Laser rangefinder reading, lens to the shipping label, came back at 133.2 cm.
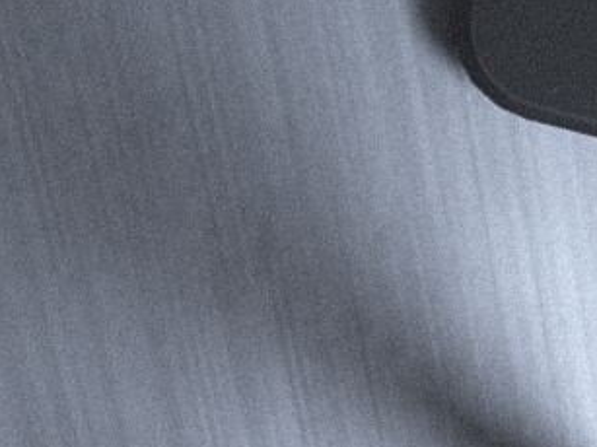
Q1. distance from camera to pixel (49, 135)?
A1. 14.7 cm

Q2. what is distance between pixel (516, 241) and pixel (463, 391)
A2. 1.9 cm

